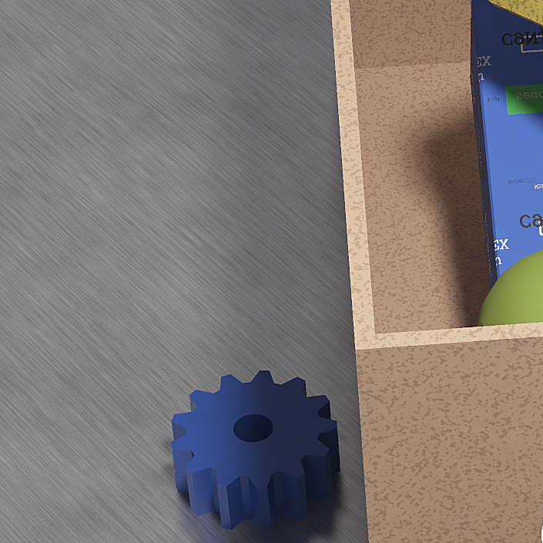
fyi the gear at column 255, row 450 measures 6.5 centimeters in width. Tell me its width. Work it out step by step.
True size = 6.5 cm, as given
So the width is 6.5 cm.
